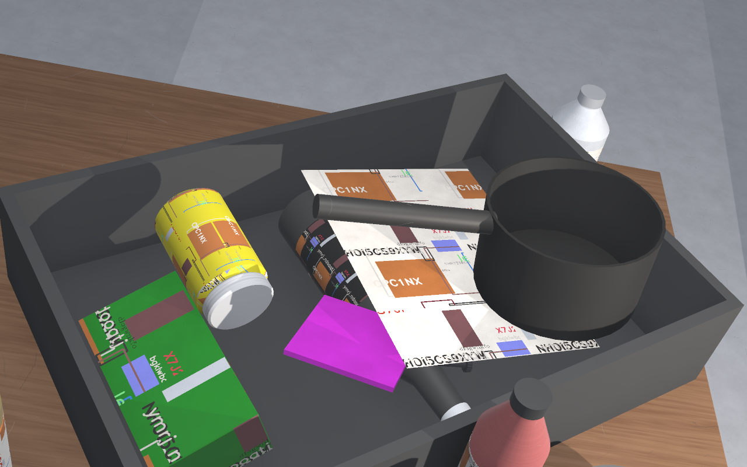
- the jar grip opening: 6.8cm
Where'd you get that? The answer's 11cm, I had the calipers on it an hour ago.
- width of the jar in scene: 11cm
